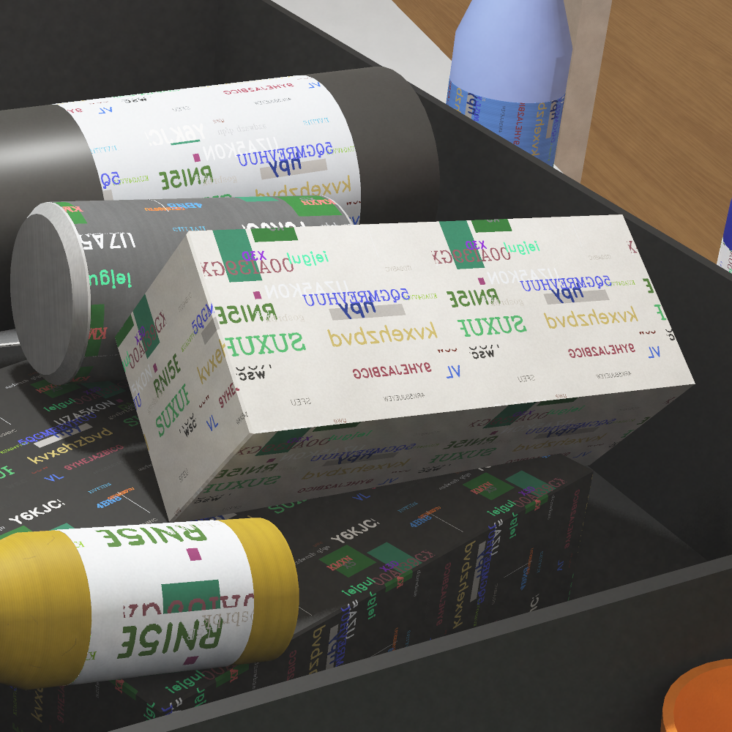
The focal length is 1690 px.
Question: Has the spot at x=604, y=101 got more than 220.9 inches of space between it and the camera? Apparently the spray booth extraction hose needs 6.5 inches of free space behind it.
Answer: No.

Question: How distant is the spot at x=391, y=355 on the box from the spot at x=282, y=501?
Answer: Around 2.7 inches.

